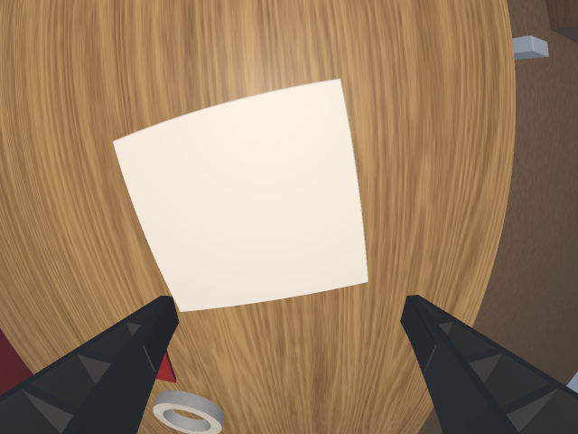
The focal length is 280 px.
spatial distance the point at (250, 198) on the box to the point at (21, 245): 32.4 cm.
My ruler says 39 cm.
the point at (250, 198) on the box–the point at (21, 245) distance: 39 cm.
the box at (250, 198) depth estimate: 21.9 cm.
